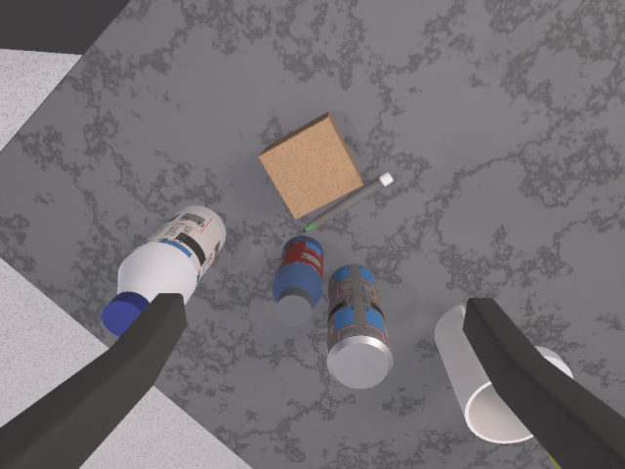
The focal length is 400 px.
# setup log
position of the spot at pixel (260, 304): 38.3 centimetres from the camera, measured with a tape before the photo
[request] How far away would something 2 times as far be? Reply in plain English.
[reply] That comes to 76.6 centimetres.
